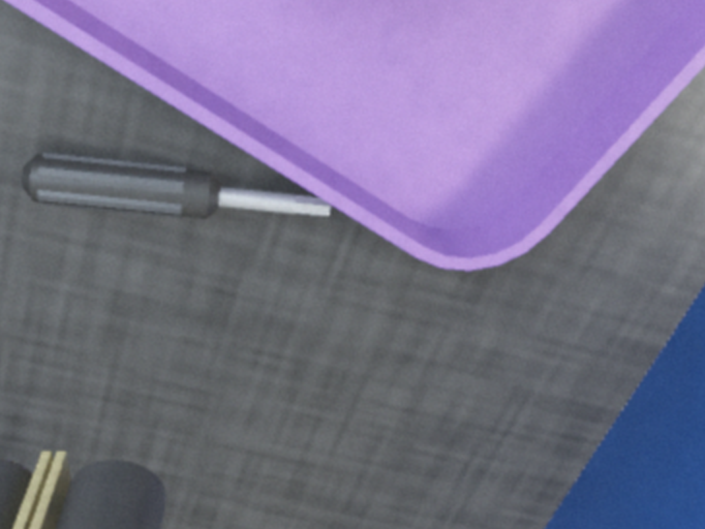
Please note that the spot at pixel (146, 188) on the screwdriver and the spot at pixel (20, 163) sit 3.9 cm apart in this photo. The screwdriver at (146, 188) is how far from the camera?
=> 18.7 cm.
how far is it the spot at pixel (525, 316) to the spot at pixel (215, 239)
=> 10.1 cm.
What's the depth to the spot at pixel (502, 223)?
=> 21.1 cm.
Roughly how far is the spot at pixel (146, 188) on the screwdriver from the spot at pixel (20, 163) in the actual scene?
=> 3.9 cm.
